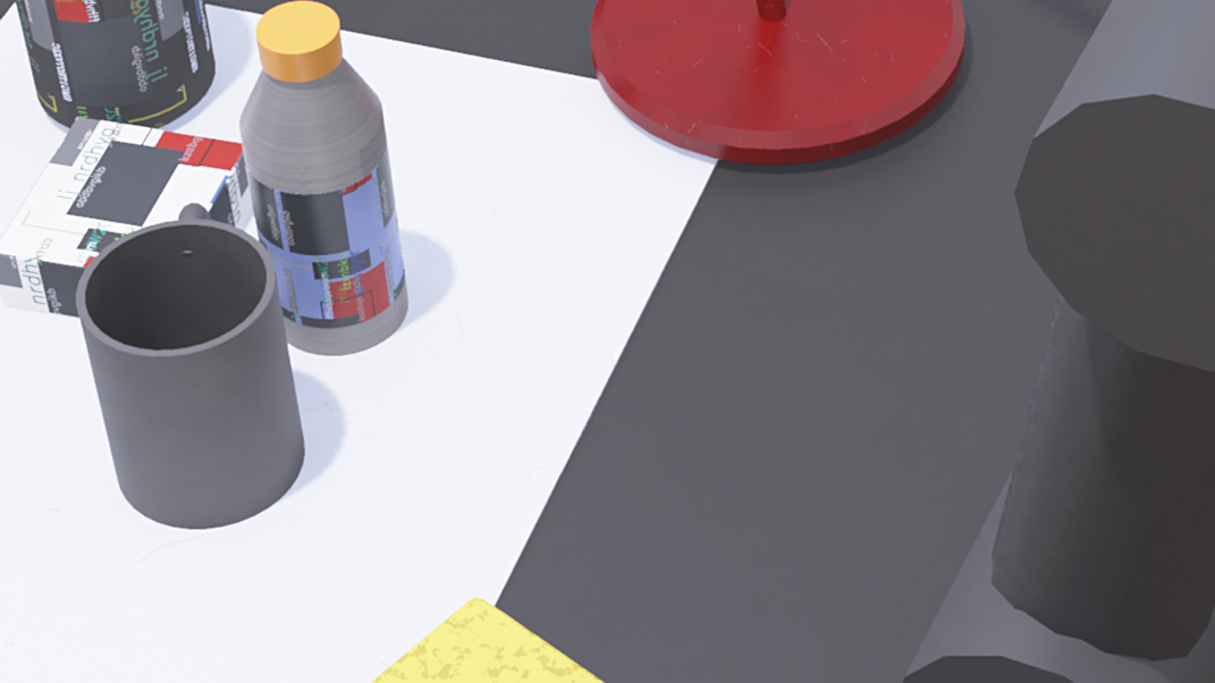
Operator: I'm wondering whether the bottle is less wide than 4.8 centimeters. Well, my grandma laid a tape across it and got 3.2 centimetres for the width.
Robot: yes
